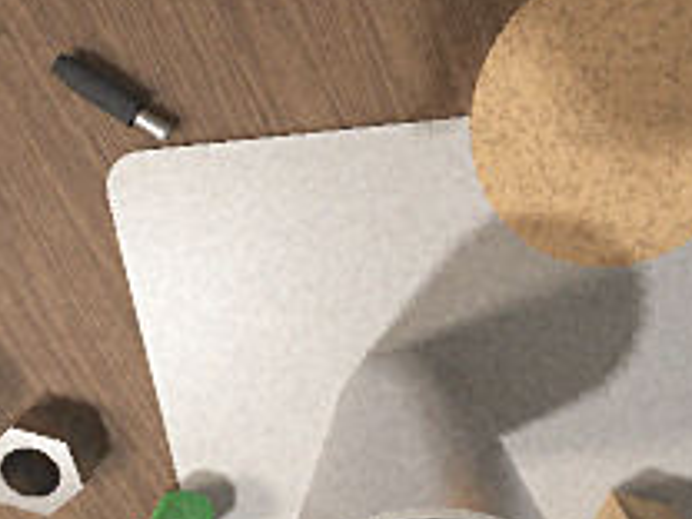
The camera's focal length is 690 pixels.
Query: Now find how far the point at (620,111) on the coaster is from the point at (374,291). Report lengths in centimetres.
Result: Roughly 9.8 cm
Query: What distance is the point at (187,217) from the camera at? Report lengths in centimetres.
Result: Roughly 23.5 cm
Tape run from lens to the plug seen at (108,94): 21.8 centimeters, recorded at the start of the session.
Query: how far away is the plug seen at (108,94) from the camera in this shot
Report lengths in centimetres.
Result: 21.8 cm
